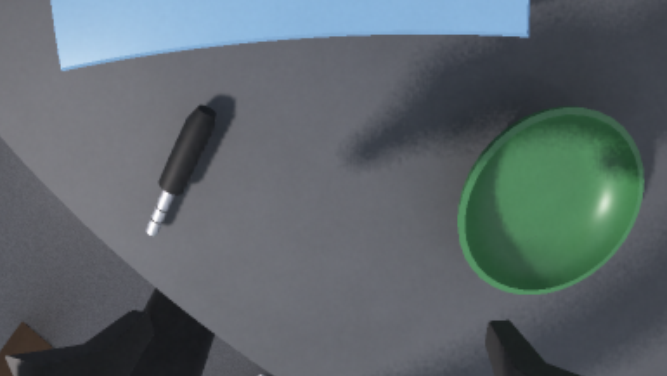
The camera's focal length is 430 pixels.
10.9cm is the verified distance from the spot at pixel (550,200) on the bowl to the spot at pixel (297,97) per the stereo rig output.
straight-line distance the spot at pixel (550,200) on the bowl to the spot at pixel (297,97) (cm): 10.9
